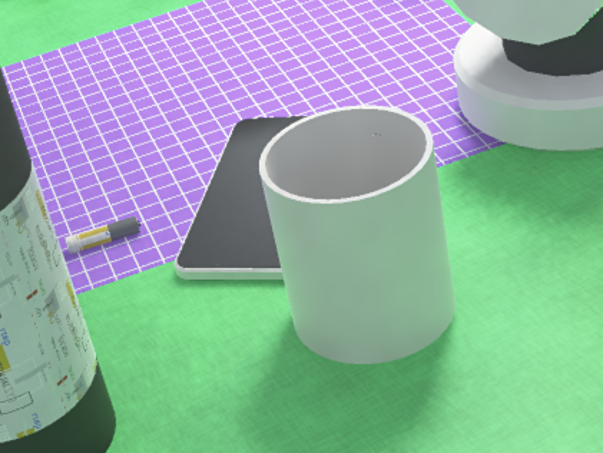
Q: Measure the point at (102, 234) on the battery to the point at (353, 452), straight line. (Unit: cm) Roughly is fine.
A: Taking depth into account, the point at (102, 234) on the battery and the point at (353, 452) are 24 centimetres apart.
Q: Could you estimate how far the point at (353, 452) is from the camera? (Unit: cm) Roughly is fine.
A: The camera depth at the point at (353, 452) is 67 centimetres.
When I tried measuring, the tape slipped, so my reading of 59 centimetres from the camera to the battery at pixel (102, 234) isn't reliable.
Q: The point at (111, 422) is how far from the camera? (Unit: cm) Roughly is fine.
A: Seen from the camera, the point at (111, 422) lies at a depth of 70 centimetres.
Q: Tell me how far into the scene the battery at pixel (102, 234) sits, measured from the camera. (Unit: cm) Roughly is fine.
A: The depth of the battery at pixel (102, 234) is 83 centimetres.
